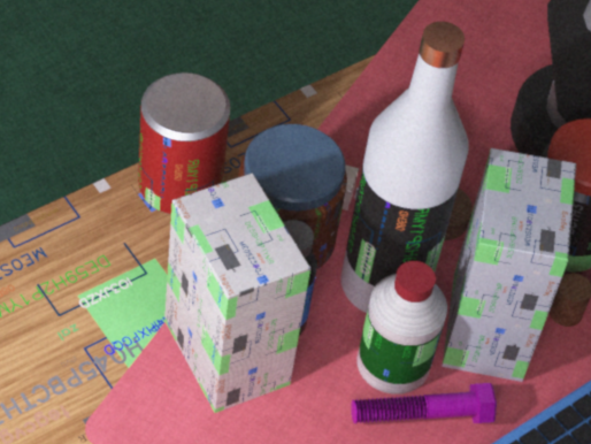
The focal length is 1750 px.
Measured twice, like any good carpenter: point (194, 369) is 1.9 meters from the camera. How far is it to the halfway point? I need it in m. 0.95 meters.
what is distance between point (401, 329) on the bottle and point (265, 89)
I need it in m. ~1.6 meters.
